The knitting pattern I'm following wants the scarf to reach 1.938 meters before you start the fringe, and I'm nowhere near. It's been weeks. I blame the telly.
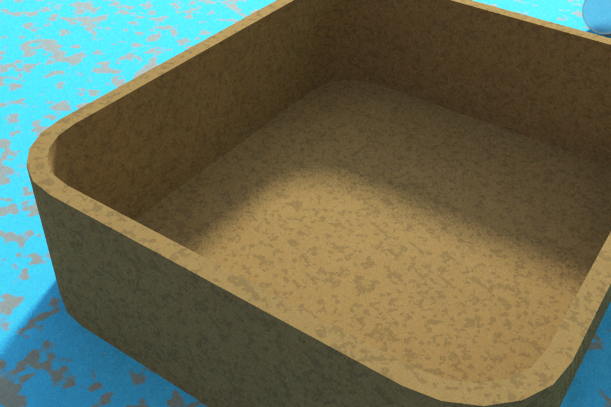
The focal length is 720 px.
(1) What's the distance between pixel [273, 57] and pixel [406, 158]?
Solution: ~0.09 meters.
